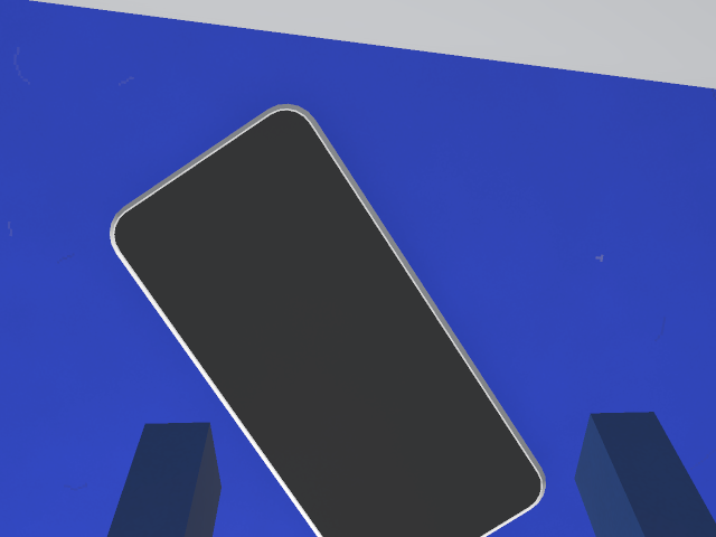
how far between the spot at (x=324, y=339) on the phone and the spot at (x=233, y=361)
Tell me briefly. About 0.029 m.
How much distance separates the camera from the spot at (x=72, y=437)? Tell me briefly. 0.215 m, roughly.
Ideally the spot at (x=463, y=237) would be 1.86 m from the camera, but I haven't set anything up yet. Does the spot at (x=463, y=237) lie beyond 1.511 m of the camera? nope
